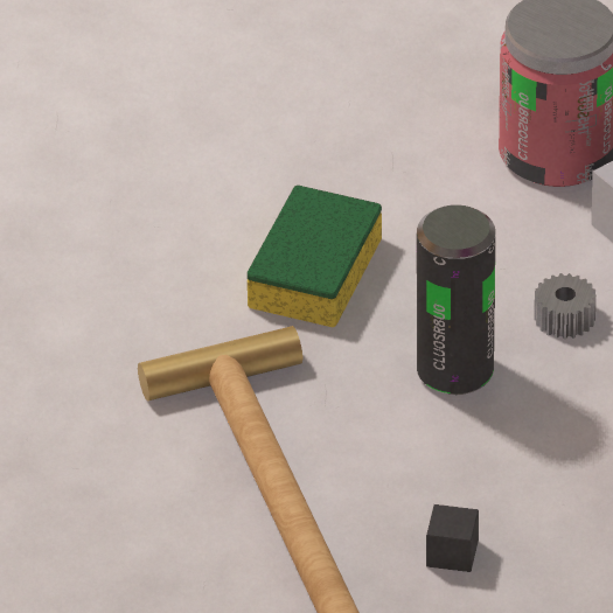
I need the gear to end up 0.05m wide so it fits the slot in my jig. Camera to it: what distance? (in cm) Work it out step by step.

Physical size ~ 4.2 cm
Edges: (535, 305), (596, 305)
Apparent size = 596 - 535 = 61 px
Focal length ~ 4930 px
Distance from the camera = focal length * physical size / apparent size = 4930 * 4.2 / 61 = 339.4 cm
